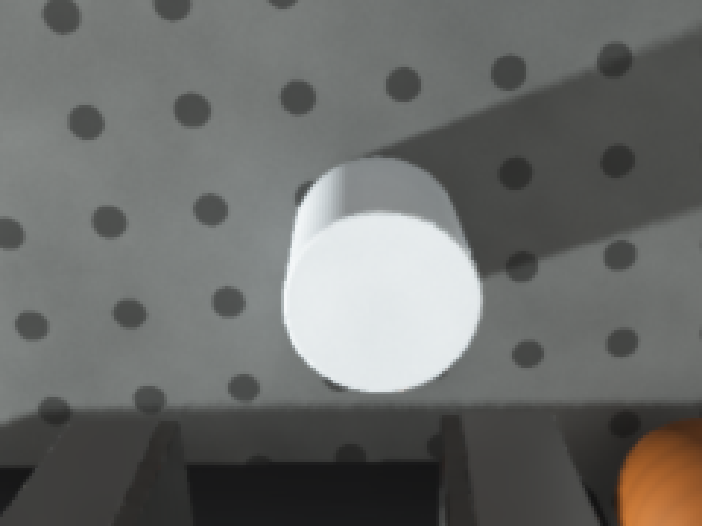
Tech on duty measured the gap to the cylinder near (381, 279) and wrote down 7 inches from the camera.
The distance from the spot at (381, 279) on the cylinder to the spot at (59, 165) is 4 inches.
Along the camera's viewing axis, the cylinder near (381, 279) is 7 inches out.
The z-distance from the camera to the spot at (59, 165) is 8 inches.
